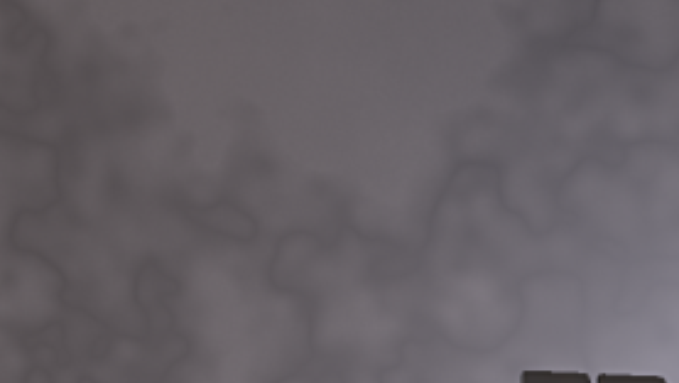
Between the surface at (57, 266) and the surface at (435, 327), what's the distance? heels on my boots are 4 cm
That's roughly 7 cm.
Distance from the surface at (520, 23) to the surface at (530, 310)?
They're about 6 cm apart.
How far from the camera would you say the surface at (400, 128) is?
The camera is 23 cm from the surface at (400, 128).
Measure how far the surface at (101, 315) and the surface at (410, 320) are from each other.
Roughly 6 cm in a straight line.
